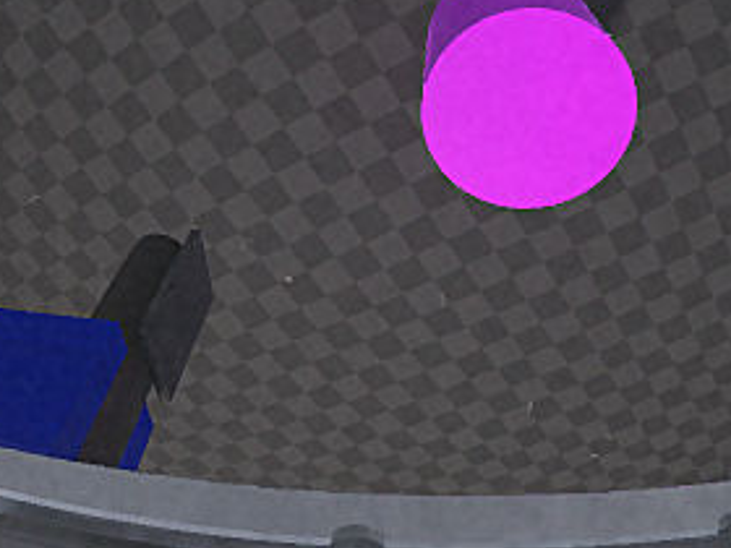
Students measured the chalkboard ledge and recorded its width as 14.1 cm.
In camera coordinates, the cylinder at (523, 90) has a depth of 14.8 cm.
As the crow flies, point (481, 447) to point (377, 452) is 4.4 cm.
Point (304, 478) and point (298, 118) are 17.6 cm apart.
